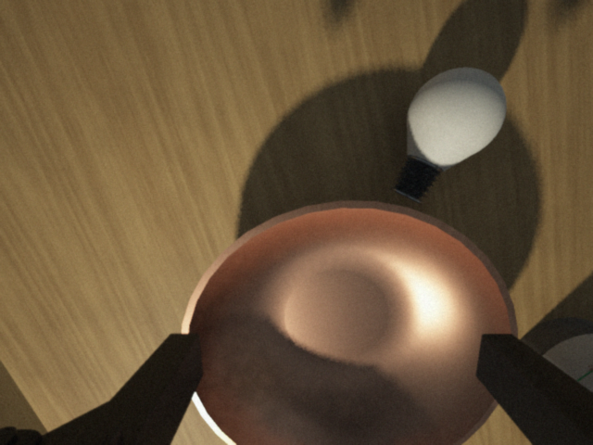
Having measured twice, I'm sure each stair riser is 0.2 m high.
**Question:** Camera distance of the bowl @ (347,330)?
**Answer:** 0.161 m

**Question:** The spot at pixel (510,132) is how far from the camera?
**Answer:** 0.135 m

